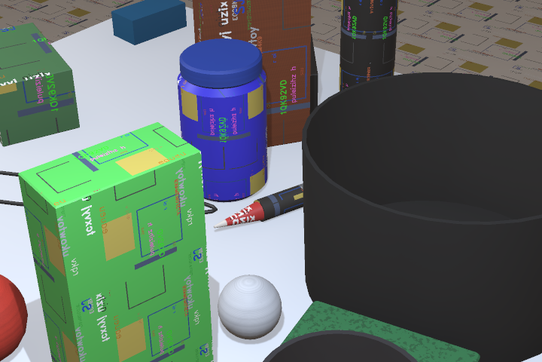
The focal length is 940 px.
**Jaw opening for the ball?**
4.1 cm

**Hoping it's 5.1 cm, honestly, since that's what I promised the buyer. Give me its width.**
4.1 cm

